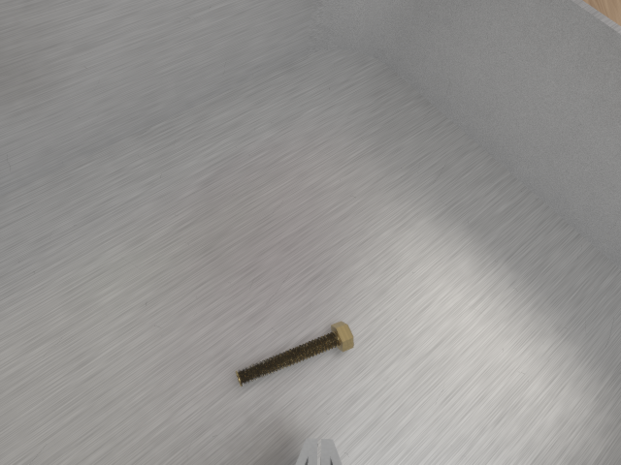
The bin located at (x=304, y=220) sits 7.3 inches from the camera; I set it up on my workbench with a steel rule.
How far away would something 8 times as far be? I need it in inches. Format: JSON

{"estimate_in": 58.4}

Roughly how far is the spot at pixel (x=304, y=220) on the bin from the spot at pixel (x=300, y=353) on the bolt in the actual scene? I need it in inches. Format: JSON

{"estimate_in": 2.3}

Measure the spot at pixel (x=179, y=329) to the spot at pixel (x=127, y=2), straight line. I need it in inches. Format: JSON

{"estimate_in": 4.6}

